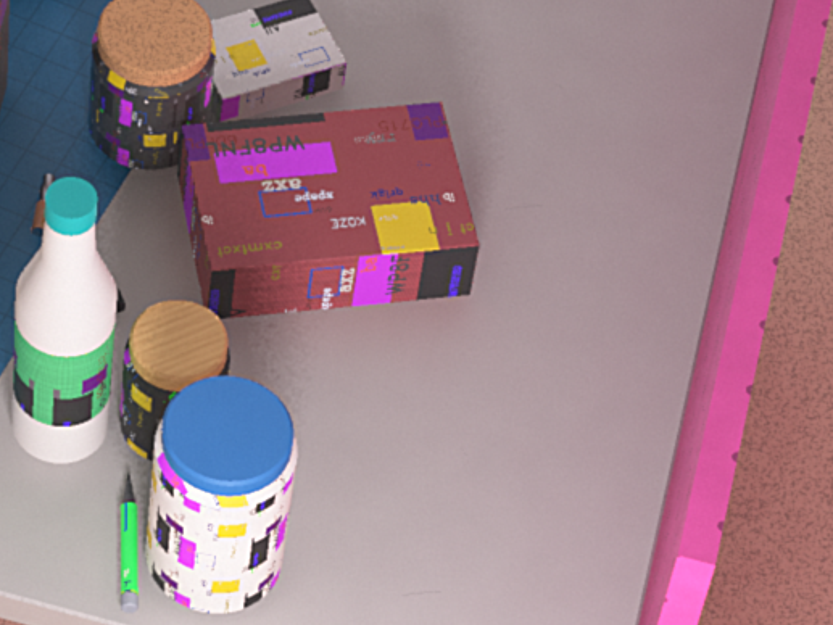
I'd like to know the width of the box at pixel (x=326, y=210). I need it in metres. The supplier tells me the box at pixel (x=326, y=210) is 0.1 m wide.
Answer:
0.1 m
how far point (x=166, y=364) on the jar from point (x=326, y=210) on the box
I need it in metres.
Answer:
0.15 m
